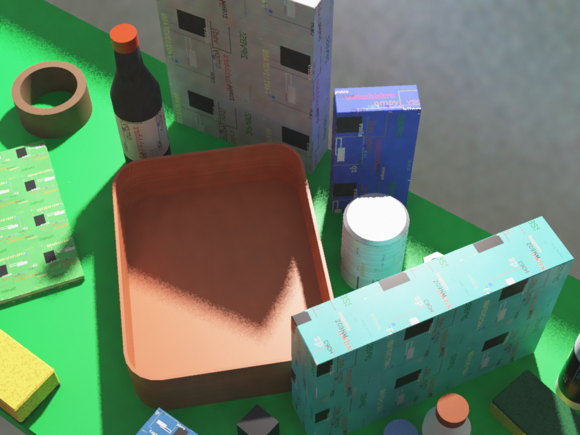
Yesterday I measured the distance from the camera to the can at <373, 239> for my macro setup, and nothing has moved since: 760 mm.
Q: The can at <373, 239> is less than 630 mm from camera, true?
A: Nope.
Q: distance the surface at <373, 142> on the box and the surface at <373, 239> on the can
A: 89 mm.
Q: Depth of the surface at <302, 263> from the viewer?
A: 841 mm.
